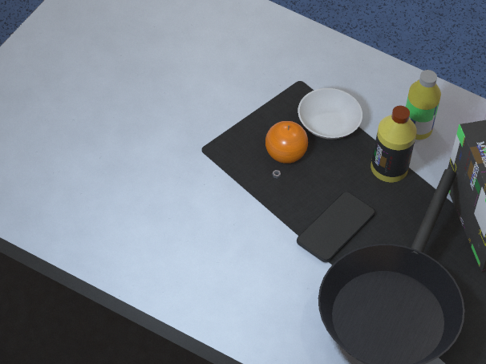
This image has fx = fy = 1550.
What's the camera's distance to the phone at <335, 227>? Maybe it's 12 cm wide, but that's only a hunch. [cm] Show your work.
Real span ≈ 6.8 cm
Edge pixels: (322, 213), (349, 240)
Span in the image = √((349 - 322)² + (240 - 213)²) = 38 px
Depth = focal length · real span / span in the image = 1550 · 6.8 / 38 = 277.4 cm
